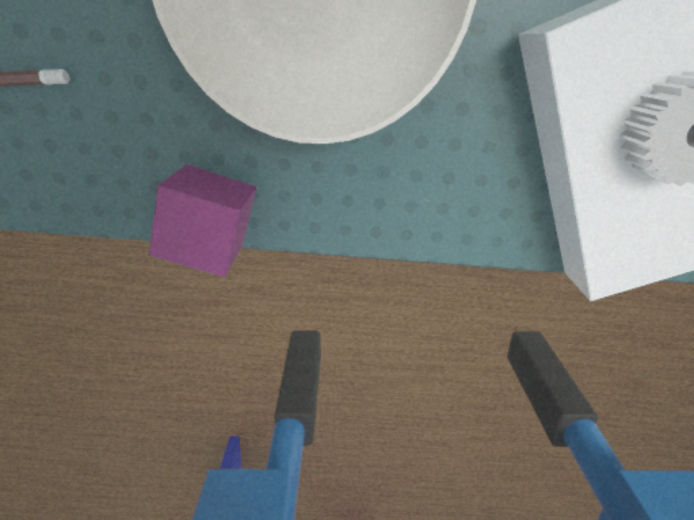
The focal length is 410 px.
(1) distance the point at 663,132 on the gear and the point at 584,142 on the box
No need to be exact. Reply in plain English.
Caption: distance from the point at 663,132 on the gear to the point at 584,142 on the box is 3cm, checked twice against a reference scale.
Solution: Straight-line distance, the point at 663,132 on the gear to the point at 584,142 on the box: 3cm.
